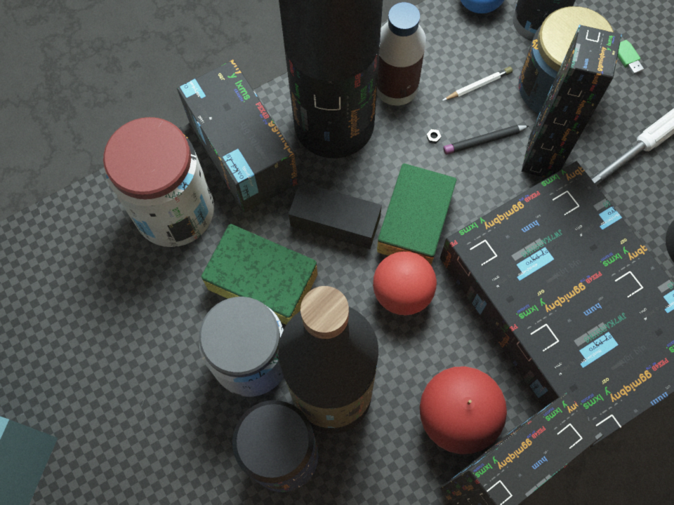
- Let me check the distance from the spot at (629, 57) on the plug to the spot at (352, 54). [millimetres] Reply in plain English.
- Straight-line distance, the spot at (629, 57) on the plug to the spot at (352, 54): 376 mm.
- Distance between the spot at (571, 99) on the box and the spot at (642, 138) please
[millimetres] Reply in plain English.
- The Euclidean distance from the spot at (571, 99) on the box to the spot at (642, 138) measures 182 mm.
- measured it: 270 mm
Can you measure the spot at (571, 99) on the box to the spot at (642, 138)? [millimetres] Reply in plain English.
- Straight-line distance, the spot at (571, 99) on the box to the spot at (642, 138): 270 mm.
